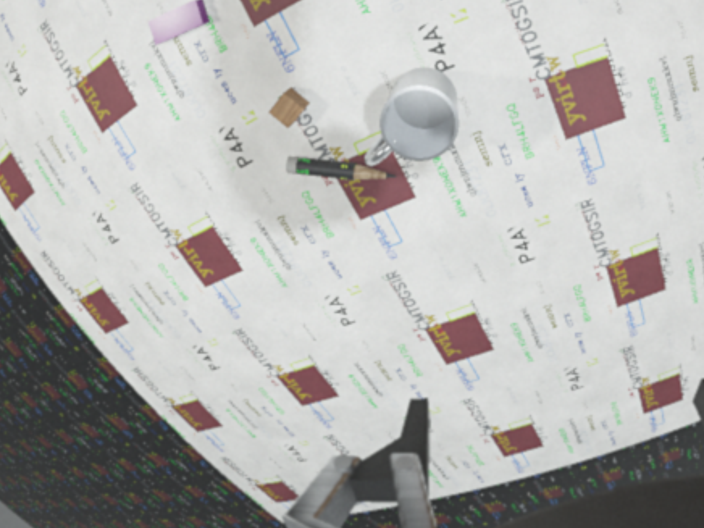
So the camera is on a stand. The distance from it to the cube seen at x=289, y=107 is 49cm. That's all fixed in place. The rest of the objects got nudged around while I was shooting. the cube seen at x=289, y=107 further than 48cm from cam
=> Yes.
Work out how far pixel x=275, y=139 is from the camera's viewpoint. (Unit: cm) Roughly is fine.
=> The depth is 54cm.
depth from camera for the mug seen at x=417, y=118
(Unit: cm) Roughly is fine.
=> The camera is 50cm from the mug seen at x=417, y=118.
